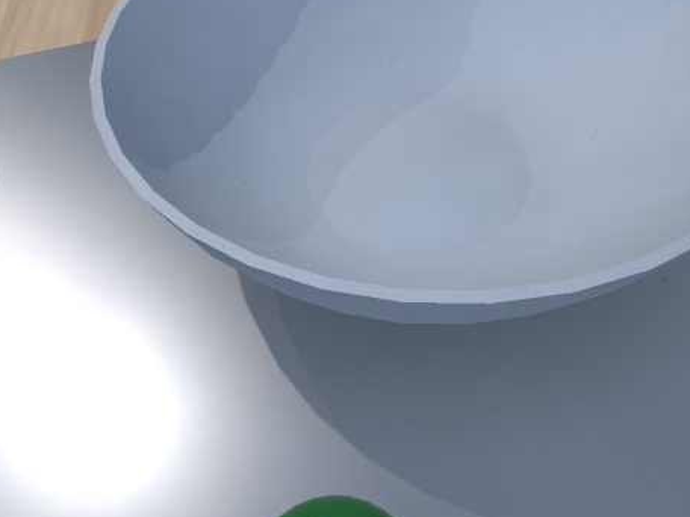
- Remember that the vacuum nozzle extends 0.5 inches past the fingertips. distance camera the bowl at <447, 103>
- About 9.6 inches
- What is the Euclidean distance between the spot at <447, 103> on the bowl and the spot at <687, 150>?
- About 3.5 inches
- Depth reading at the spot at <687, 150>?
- About 7.2 inches
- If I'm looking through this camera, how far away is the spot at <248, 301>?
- About 7.7 inches
